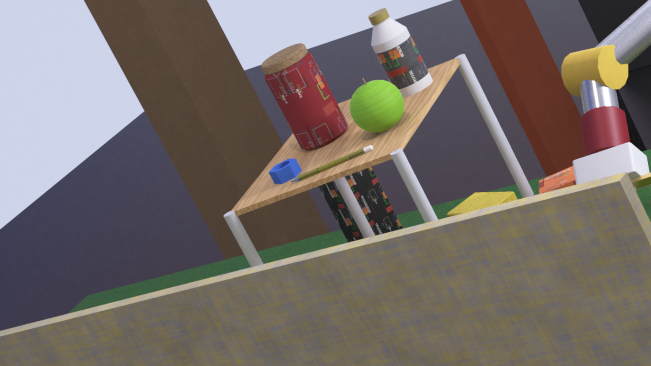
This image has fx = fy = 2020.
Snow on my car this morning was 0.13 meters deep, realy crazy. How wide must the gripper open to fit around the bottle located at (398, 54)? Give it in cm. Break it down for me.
Distance: about 302.2 cm
Endpoints: (379, 60), (413, 43)
Size in the image = sqrt((413 - 379)^2 + (60 - 43)^2) = 38 px
Real size = distance * size in the image / focal length = 302.2 * 38 / 2020 = 5.7 cm
